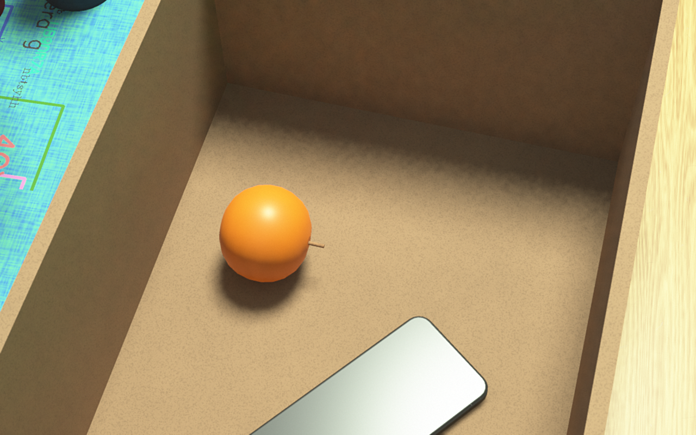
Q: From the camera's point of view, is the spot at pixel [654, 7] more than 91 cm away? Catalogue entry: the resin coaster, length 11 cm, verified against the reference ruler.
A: No.
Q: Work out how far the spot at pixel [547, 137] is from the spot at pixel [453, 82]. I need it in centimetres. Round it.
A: 8
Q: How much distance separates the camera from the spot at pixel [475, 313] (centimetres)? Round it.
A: 82
